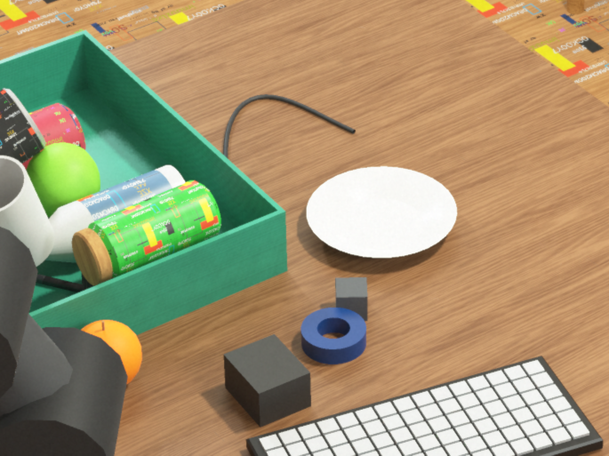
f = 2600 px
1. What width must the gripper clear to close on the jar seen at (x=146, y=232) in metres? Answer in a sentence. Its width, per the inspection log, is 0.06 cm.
That 0.06 cm doesn't fit this picture. I'd estimate 0.06 m.
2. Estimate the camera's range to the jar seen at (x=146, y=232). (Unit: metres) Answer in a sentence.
It's about 2.51 m away.
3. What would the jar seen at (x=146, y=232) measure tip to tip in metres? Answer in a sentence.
That's around 0.15 m.
